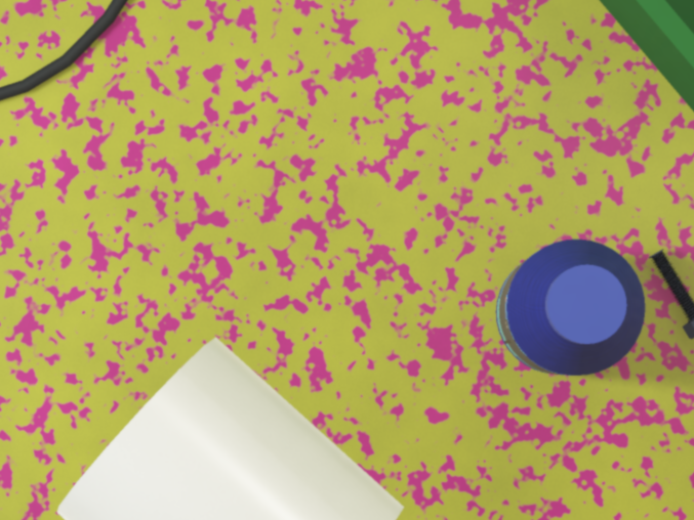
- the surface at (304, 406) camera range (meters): 1.105
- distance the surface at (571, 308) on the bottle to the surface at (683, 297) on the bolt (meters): 0.17
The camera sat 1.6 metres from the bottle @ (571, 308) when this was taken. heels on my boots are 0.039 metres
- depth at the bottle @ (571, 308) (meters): 1.6
